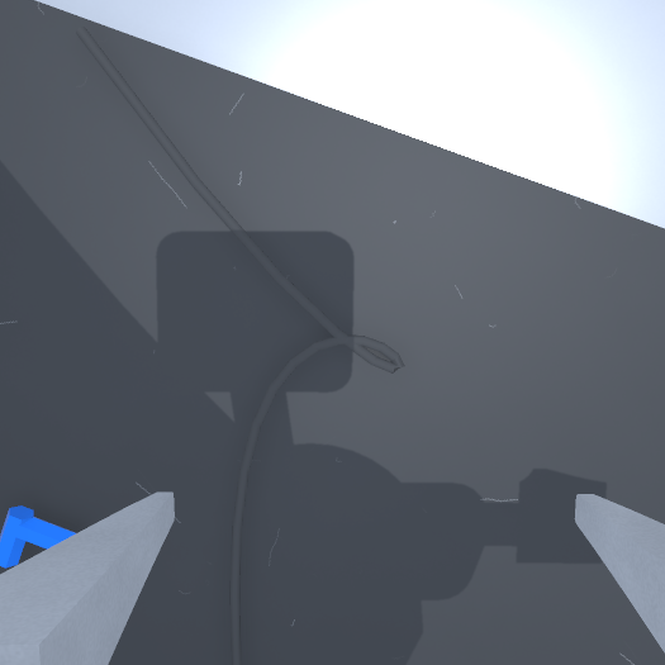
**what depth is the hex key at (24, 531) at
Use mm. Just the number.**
182

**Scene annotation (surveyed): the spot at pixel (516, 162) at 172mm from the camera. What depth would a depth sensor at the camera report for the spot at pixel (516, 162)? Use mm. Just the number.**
172

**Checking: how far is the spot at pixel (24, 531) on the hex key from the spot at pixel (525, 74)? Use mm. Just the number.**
199

